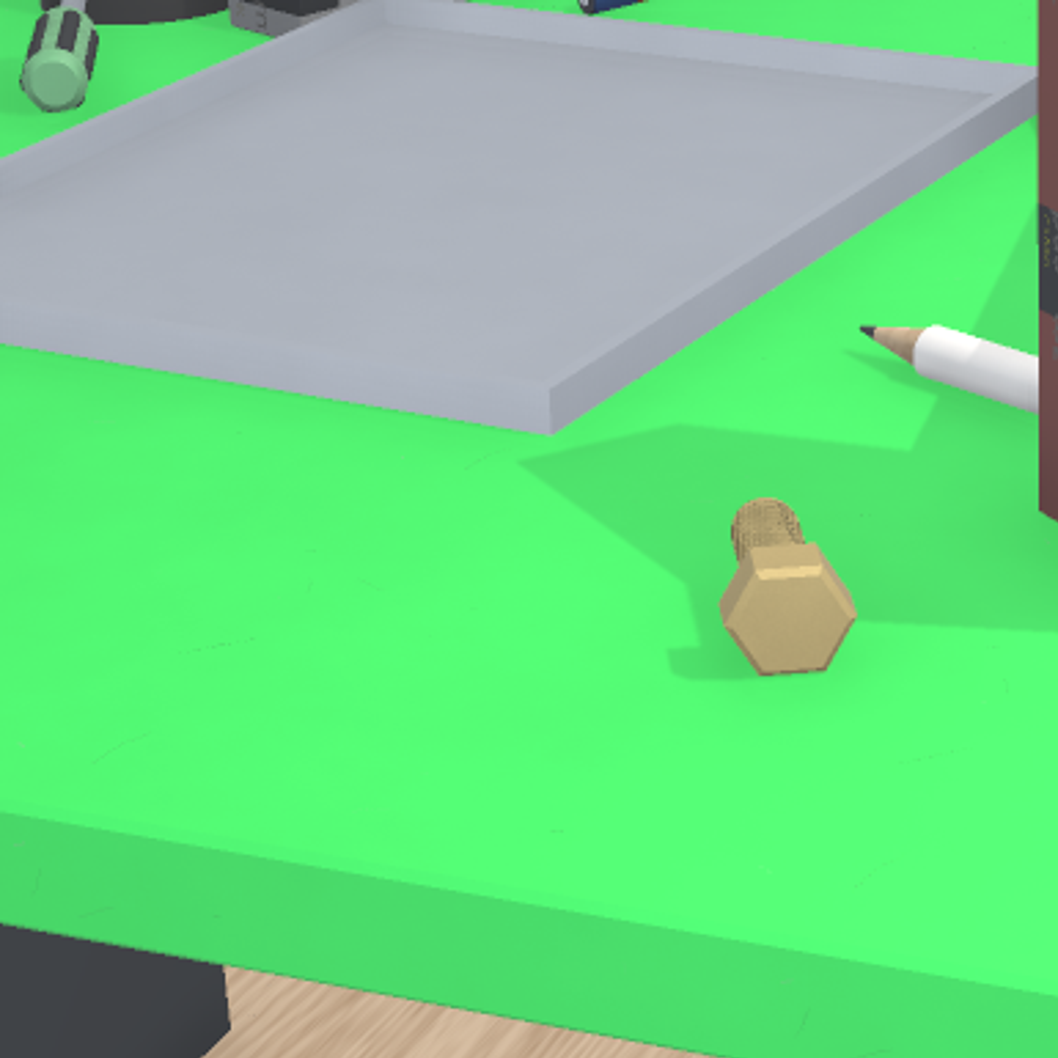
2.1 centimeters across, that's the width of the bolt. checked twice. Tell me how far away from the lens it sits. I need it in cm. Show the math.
True size ≈ 2.1 cm (given)
Edge pixels: (727, 625), (825, 560)
Apparent size = √((825 - 727)² + (625 - 560)²) = 118 px
Focal length ≈ 3640 px
Depth = focal length · true size / apparent size = 3640 · 2.1 / 118 = 64.8 cm
